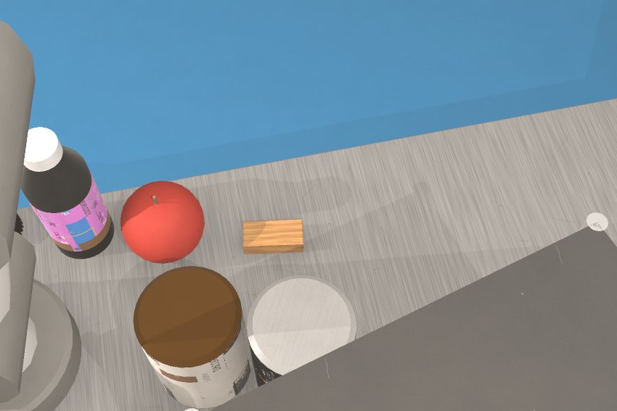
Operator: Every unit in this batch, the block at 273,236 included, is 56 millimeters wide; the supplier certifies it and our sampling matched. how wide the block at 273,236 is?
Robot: 56 millimeters.
